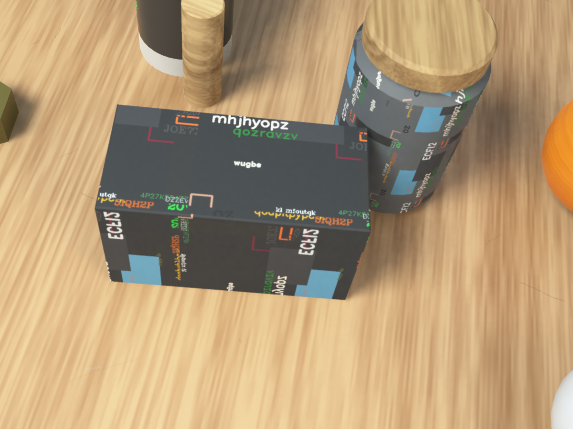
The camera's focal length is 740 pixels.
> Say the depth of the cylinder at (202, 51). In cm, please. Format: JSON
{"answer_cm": 40.8}
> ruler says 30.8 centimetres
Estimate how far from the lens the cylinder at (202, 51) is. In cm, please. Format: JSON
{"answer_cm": 30.8}
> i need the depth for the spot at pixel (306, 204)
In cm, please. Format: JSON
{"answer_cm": 25.1}
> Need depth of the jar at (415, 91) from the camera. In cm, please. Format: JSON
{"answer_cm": 25.4}
